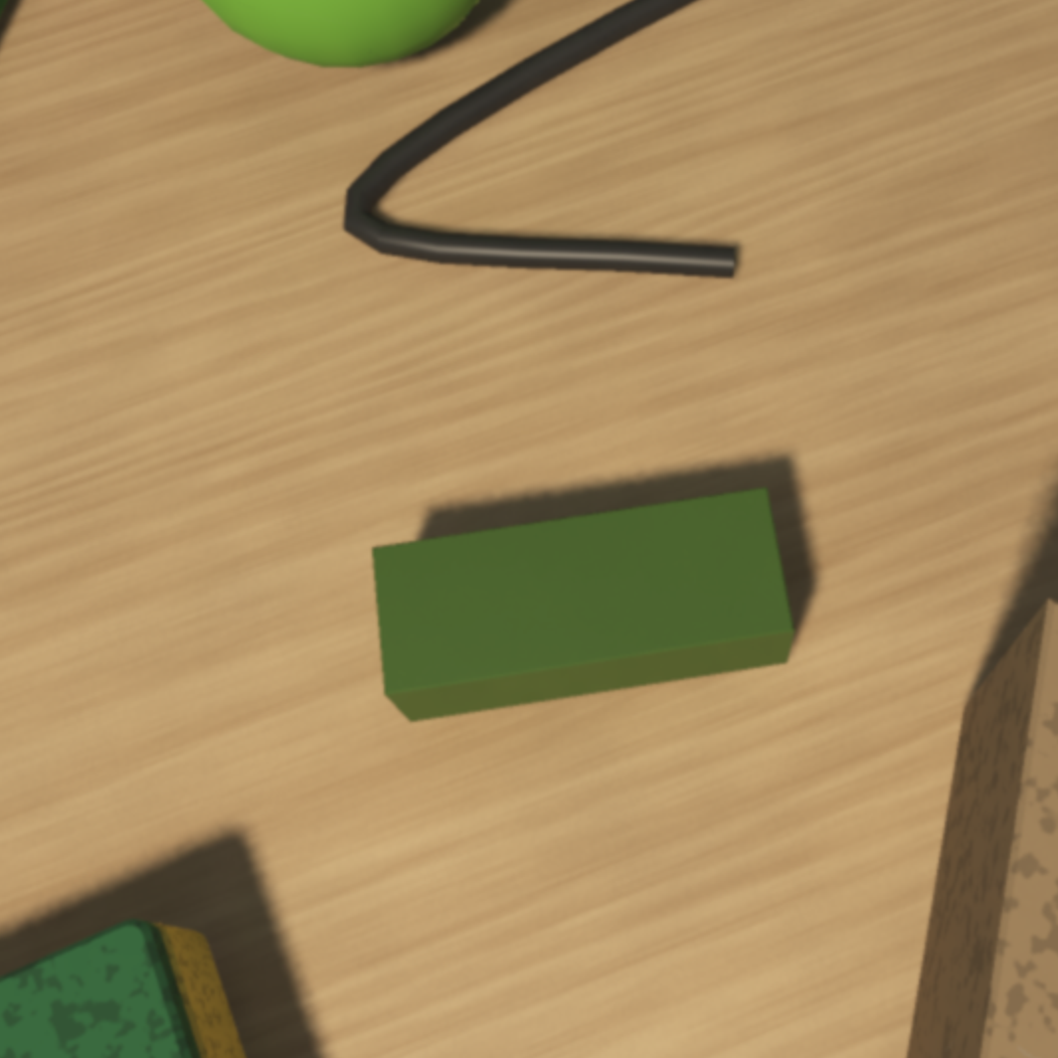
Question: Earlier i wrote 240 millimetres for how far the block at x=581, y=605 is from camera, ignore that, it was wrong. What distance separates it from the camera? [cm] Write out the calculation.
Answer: Physical size ≈ 3.1 cm
Opposite edges: (566, 517), (594, 694)
Size in the image = √((594 - 566)² + (694 - 517)²) = 179 px
Focal length ≈ 1400 px
Distance = focal length × physical size / size in the image = 1400 × 3.1 / 179 = 24.2 cm
